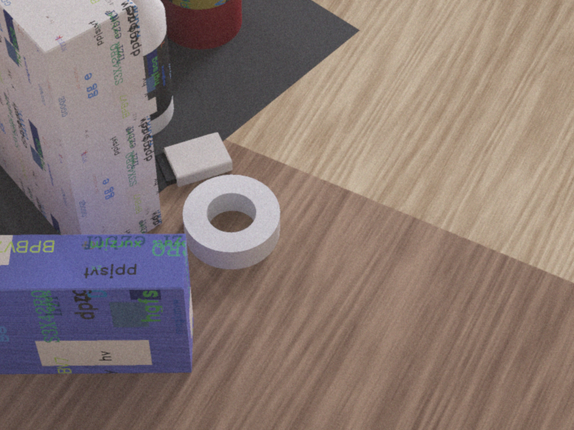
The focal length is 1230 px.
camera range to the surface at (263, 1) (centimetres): 93.4
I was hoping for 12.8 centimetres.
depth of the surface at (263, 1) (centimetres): 93.4
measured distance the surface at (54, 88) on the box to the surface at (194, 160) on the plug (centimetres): 18.7
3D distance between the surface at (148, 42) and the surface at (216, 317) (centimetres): 18
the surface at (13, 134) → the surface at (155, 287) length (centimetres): 16.5
